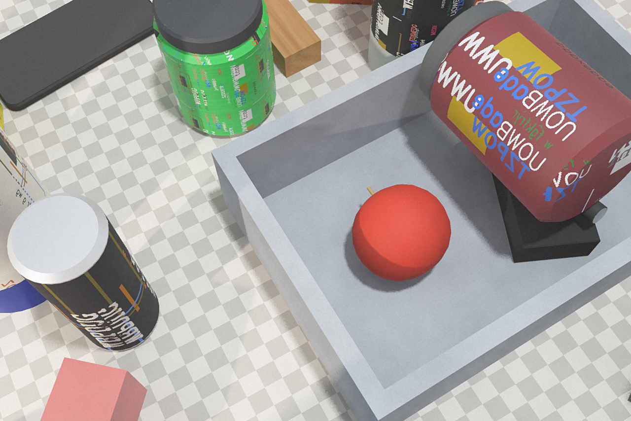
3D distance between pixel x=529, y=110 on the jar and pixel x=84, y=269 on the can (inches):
10.4
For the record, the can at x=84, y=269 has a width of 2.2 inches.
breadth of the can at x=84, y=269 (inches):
2.2
